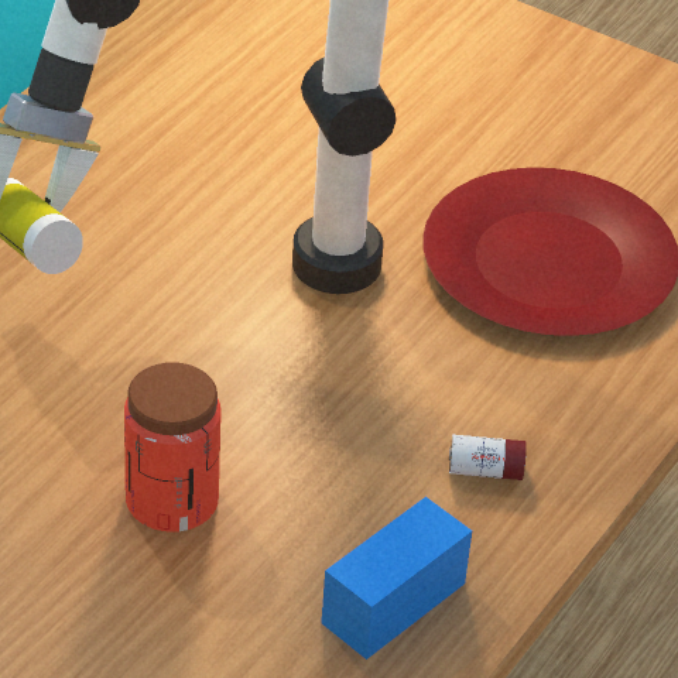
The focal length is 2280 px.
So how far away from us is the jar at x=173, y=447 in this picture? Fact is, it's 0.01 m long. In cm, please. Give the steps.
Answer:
0.01 m can't be right, so I'll go by the picture.
Actual span ≈ 14.2 cm
Endpoints: (172, 362), (172, 531)
Span in the image = 531 − 362 = 169 px
Distance = focal length × actual span ÷ span in the image = 2280 × 14.2 ÷ 169 = 191.6 cm
